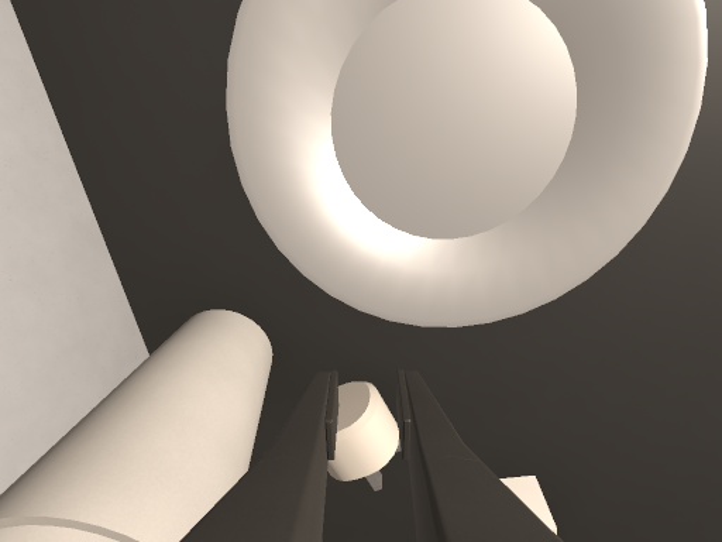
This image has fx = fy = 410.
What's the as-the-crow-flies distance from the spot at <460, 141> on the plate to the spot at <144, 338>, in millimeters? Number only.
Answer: 175
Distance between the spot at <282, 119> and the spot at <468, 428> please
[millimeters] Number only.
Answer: 180
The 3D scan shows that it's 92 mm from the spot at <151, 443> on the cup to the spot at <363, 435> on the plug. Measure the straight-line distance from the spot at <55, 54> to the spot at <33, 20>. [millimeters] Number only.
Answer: 12
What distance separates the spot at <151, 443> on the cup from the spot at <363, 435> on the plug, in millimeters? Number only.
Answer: 92
